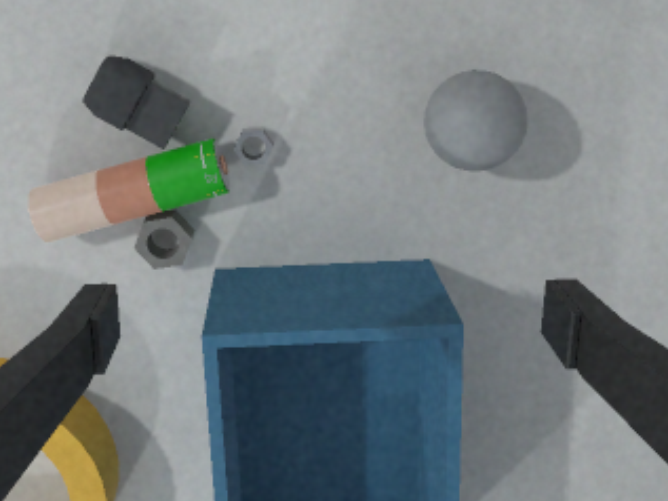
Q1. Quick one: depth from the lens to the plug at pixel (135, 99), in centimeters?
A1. 25 cm

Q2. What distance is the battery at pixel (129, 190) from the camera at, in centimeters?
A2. 25.9 cm

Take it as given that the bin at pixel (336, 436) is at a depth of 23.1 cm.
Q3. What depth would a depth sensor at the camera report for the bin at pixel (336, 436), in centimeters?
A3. 23.1 cm

